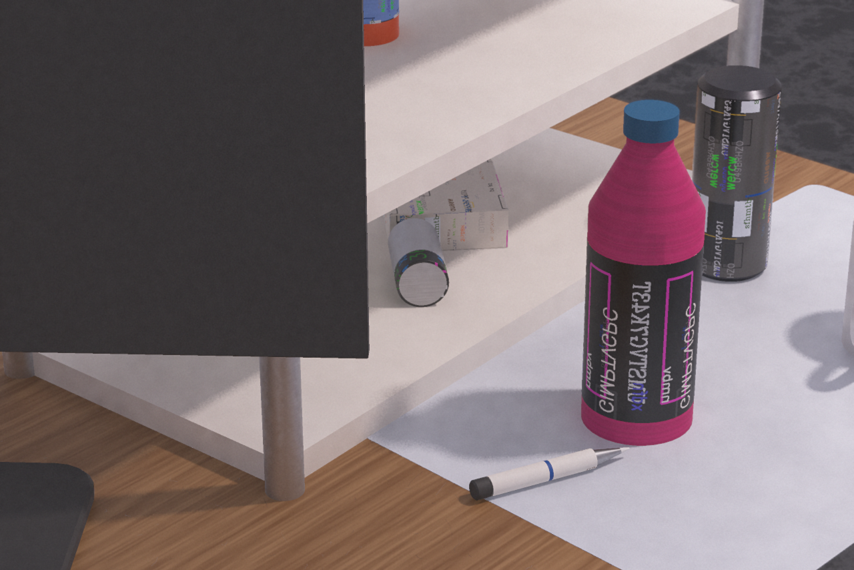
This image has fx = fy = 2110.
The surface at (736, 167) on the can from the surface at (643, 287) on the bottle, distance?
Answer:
approx. 21.5 cm
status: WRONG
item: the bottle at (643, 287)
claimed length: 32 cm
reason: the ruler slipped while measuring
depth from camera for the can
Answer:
approx. 134.3 cm
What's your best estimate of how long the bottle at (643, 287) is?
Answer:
approx. 19.9 cm
